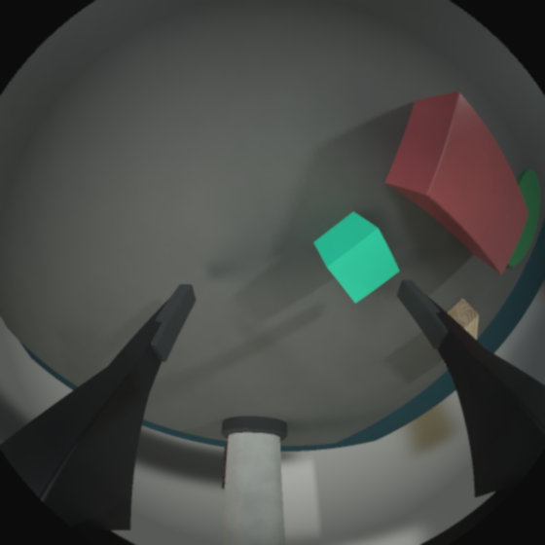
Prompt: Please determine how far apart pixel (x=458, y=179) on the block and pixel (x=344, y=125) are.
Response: Just about 51 mm.

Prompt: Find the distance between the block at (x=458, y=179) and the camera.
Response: Somewhere near 46 mm.

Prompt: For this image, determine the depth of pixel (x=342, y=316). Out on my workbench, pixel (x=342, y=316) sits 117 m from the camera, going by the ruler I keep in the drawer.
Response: I think there's been a mix-up: it looks like 117 mm, not 117 m.

